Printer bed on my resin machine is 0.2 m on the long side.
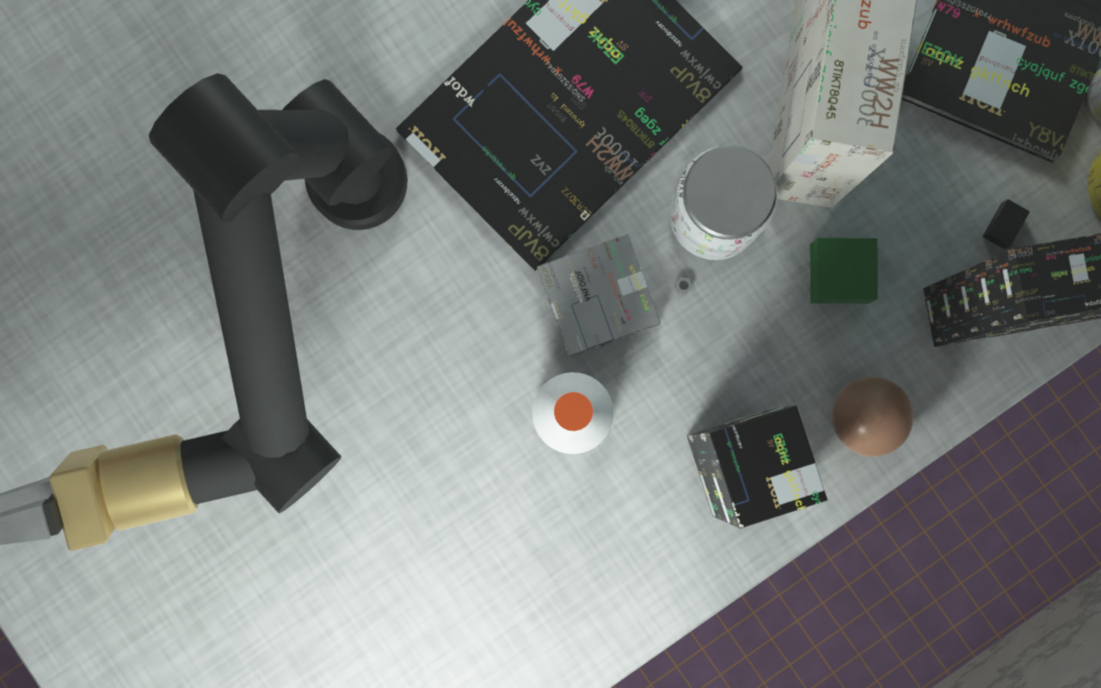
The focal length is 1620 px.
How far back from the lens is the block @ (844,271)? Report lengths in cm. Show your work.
Real size ~ 5.5 cm
Edges: (810, 270), (876, 270)
Apparent size = 876 - 810 = 66 px
Distance = focal length * real size / apparent size = 1620 * 5.5 / 66 = 135.0 cm
